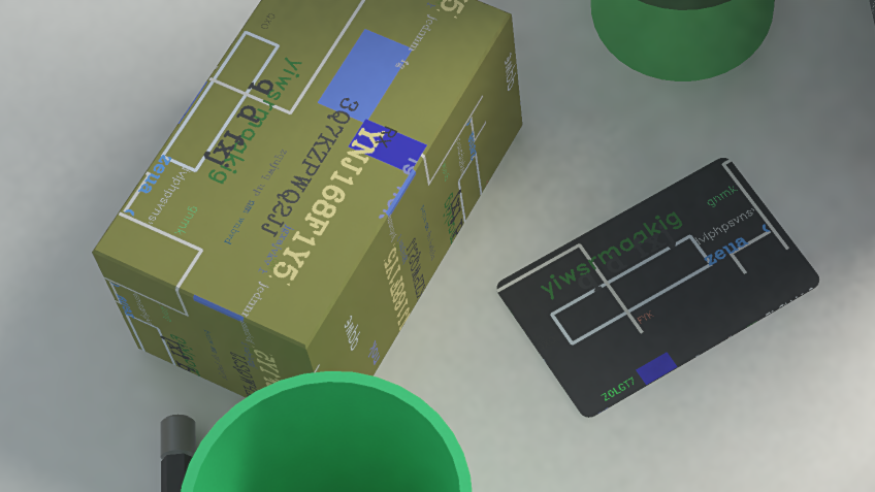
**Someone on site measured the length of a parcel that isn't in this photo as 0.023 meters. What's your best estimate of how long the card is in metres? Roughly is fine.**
0.09 meters or so.

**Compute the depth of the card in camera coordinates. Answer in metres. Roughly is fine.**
Somewhere near 0.67 meters.

